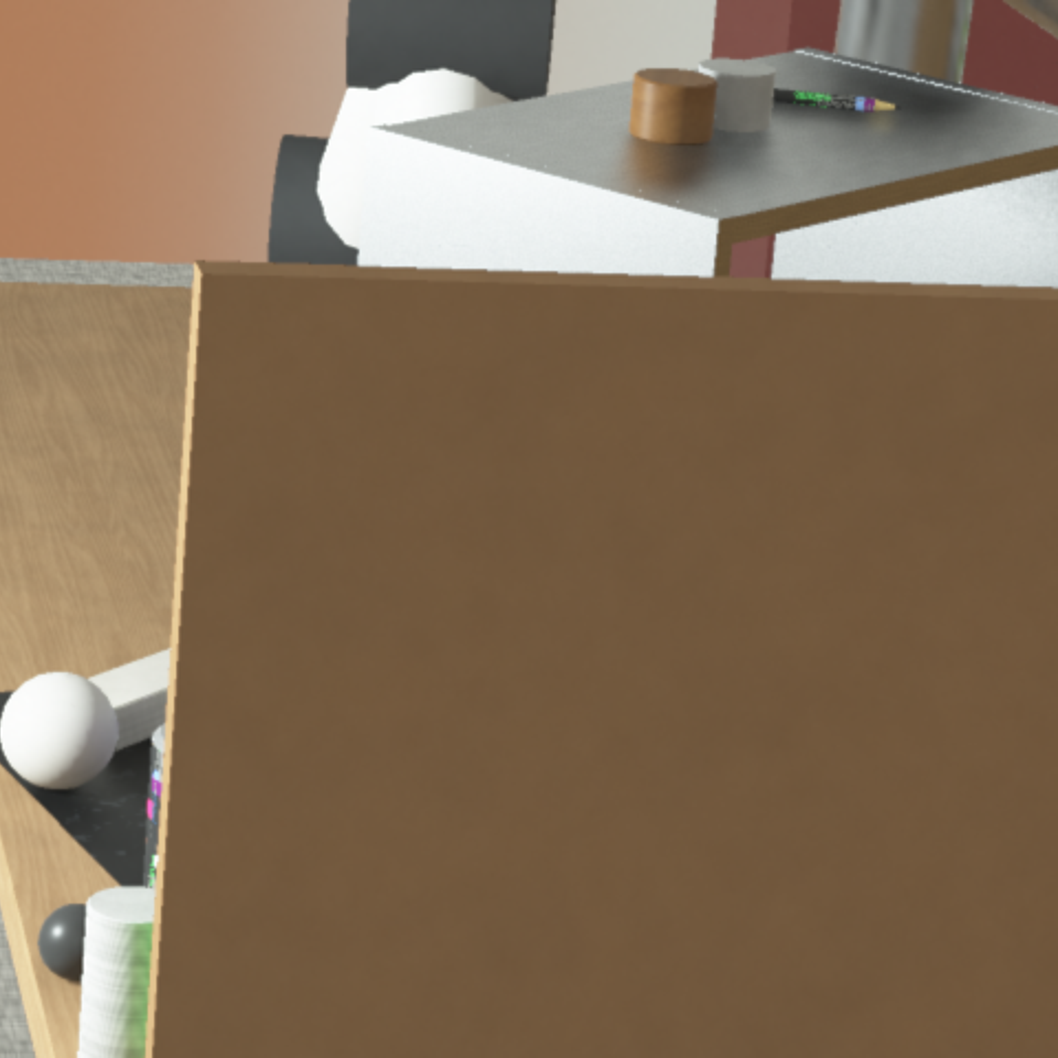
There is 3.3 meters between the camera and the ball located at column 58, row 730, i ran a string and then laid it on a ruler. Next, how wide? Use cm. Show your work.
Distance from the camera = 330.0 cm, as given
Edges: (1, 730), (115, 730)
Apparent size = 115 - 1 = 114 px
Focal length ≈ 4810 px
Physical size = distance from the camera × apparent size / focal length = 330.0 × 114 / 4810 = 7.8 cm
